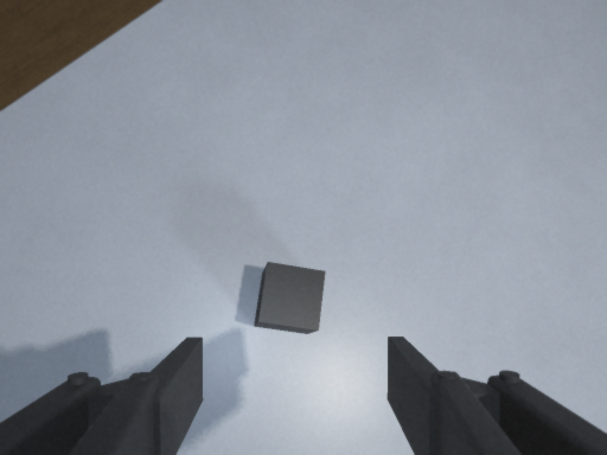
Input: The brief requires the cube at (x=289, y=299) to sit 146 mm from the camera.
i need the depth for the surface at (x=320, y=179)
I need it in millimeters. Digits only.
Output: 320
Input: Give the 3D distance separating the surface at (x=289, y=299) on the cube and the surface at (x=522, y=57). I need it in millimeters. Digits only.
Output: 291
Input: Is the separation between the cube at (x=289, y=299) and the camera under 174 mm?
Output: no
